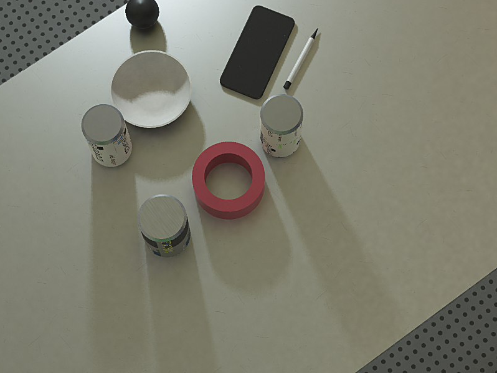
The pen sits 187 cm from the camera.
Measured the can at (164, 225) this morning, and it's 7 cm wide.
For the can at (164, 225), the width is 7 cm.
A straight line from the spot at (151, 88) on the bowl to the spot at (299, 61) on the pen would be 24 cm long.
